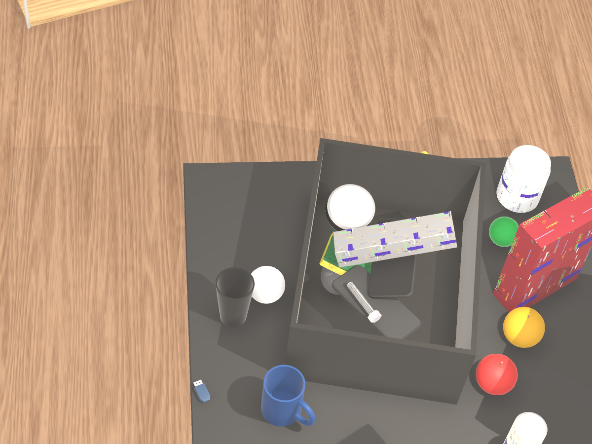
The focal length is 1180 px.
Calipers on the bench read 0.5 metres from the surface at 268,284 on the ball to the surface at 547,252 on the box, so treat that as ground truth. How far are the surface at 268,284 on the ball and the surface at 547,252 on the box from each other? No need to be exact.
Straight line: 0.5 metres.
